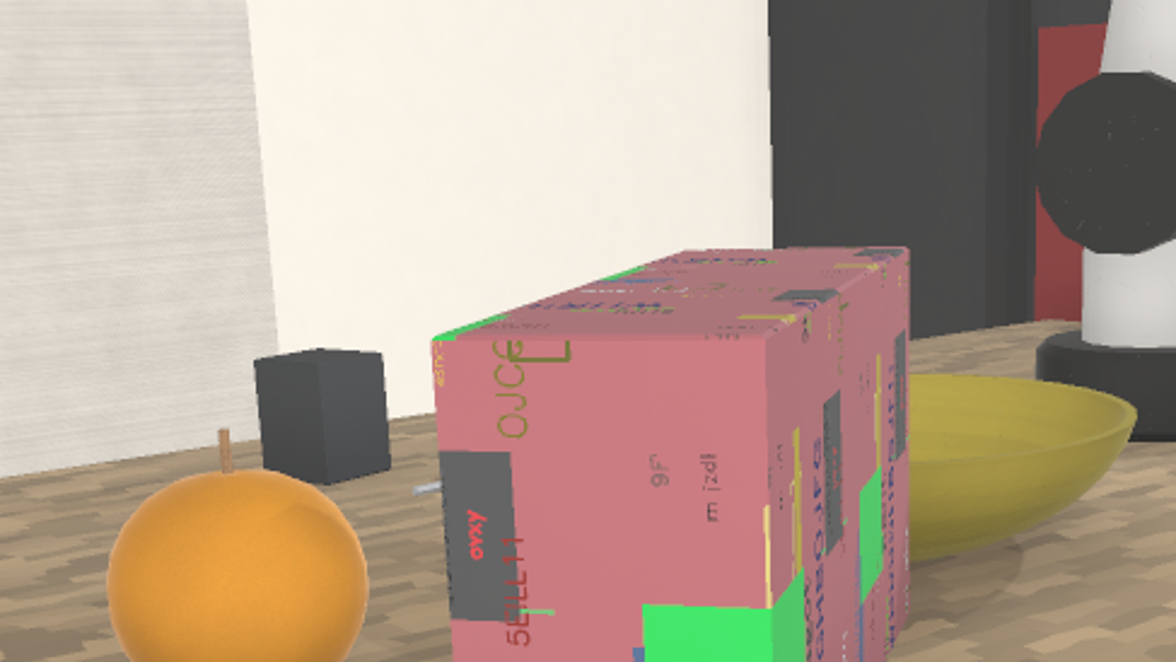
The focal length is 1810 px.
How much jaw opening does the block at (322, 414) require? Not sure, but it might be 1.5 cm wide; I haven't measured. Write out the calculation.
Distance from the camera ≈ 69.0 cm
Endpoints: (258, 422), (383, 411)
Apparent span = √((383 - 258)² + (422 - 411)²) = 125 px
Real span = distance from the camera × apparent span / focal length = 69.0 × 125 / 1810 = 4.8 cm
